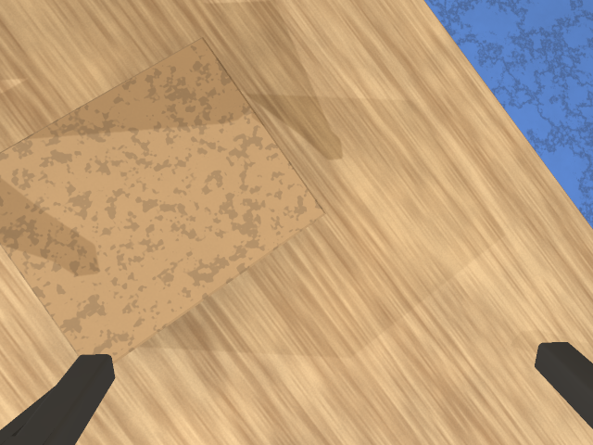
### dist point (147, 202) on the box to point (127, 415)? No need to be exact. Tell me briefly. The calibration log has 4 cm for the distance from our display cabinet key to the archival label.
I'd say 10 cm.

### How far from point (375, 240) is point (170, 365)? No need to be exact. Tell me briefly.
The distance is about 11 cm.

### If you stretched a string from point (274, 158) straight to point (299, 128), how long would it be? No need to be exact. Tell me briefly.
Close to 6 cm.

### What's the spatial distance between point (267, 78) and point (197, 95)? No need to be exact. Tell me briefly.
I'd say 7 cm.

